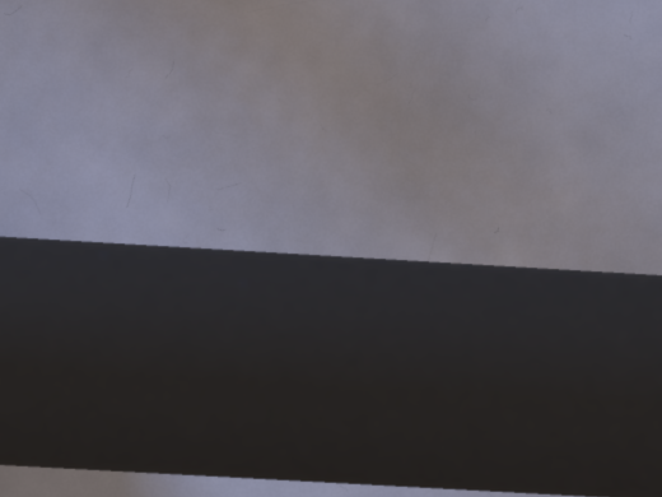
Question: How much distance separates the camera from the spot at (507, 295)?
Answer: I'd estimate 105.1 cm.

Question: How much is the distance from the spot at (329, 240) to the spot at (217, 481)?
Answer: About 8.3 cm, straight-line.

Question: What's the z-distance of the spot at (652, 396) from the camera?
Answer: It's 104.5 cm away.

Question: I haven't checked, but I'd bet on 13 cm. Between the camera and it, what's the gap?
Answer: Roughly 104.5 cm from the viewpoint.

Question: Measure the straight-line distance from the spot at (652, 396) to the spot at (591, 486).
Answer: ~2.7 cm

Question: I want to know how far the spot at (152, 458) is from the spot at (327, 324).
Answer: Straight line: 5 cm.

